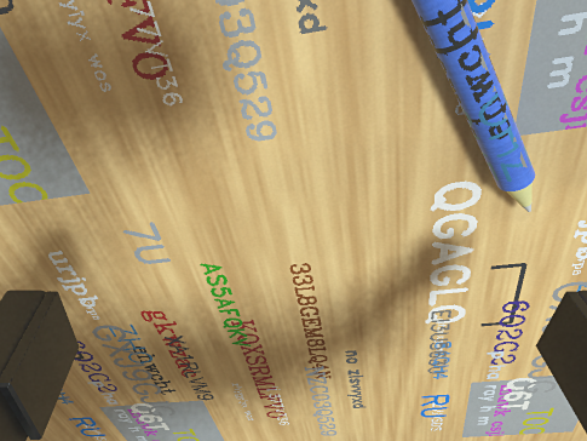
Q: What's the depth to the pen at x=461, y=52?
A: 96 mm.
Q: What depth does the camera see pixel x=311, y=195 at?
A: 131 mm.
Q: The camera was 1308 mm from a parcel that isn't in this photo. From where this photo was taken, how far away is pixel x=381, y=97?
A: 112 mm.
